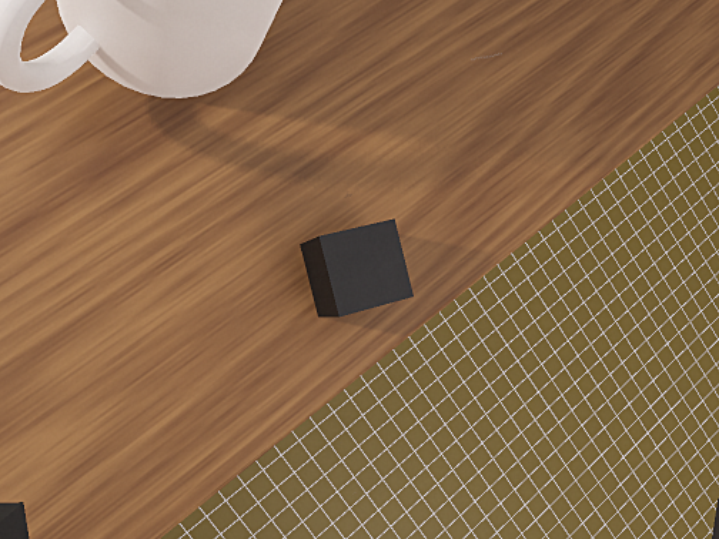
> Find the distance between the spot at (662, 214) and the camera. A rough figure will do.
Around 132 centimeters.
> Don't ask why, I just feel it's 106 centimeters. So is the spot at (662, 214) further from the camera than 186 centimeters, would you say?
no
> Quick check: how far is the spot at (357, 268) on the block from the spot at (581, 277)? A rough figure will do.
106 centimeters
